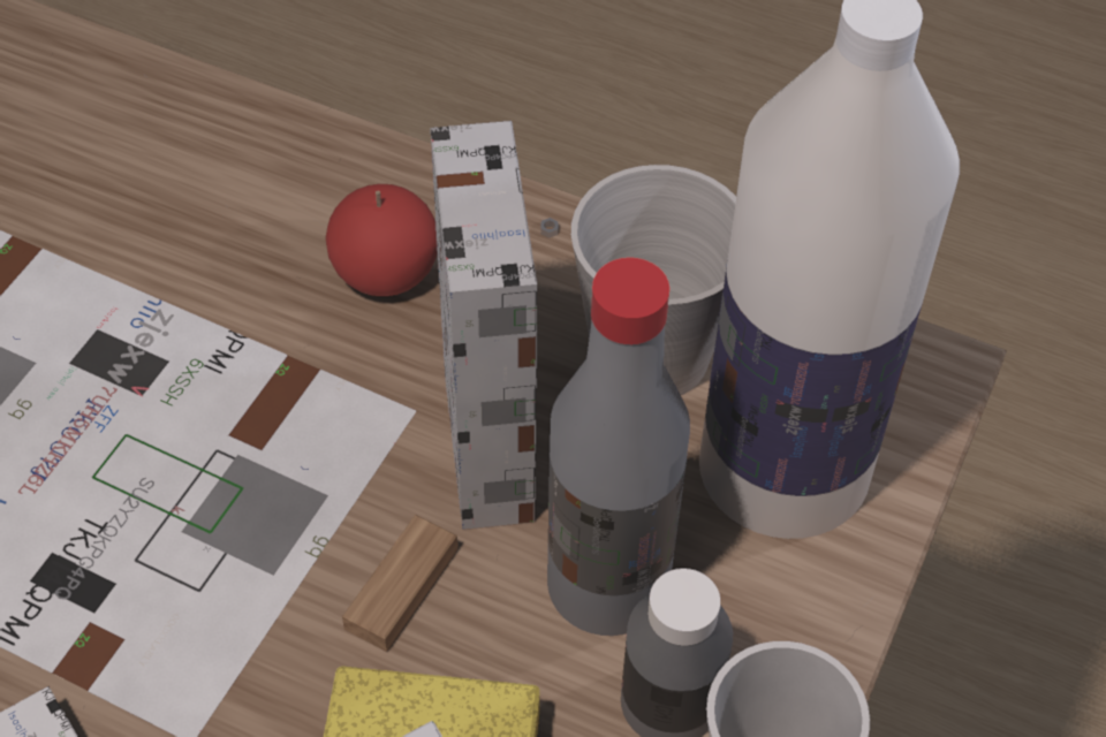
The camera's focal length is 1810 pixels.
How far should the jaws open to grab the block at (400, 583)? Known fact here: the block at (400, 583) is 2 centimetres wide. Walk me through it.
True size ~ 2.0 cm (from the question)
No estimate is needed, so the answer is 2.0 cm.
